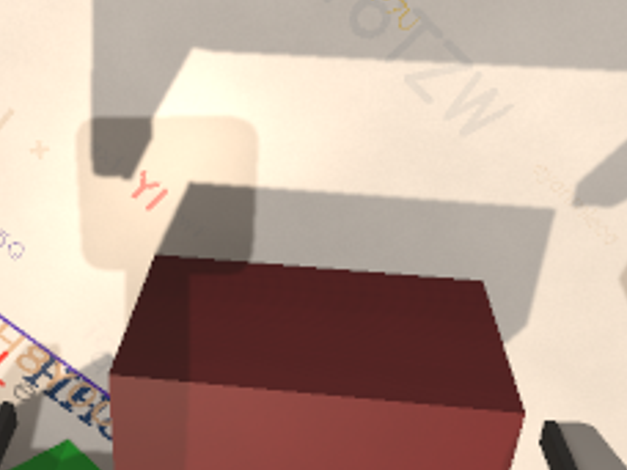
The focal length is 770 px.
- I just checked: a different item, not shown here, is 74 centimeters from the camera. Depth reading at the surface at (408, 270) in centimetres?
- 19.2 centimeters.
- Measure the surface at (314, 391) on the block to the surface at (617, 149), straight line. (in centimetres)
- 8.6 centimeters.
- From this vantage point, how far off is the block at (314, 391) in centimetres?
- 15.2 centimeters.
